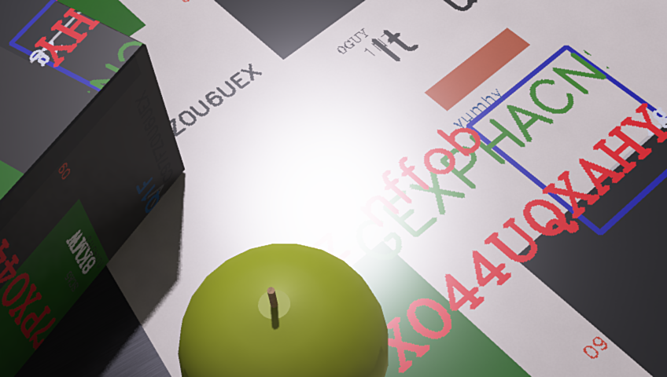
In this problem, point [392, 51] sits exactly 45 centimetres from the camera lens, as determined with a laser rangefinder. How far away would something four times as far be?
180 centimetres
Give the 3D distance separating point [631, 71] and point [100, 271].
About 22.2 centimetres
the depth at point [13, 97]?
About 35 centimetres
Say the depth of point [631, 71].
About 43.8 centimetres
